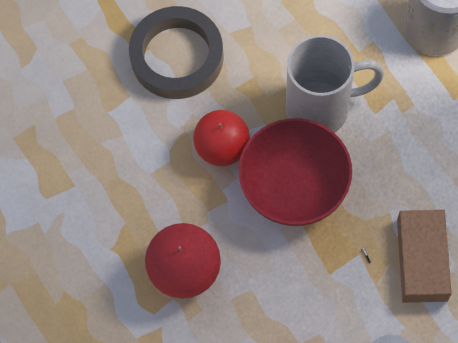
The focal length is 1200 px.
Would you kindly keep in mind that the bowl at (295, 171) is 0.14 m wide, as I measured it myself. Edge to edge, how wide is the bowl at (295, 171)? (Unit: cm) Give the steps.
Real size ≈ 14.0 cm (as stated)
There's nothing to calculate: the width is 14.0 cm.
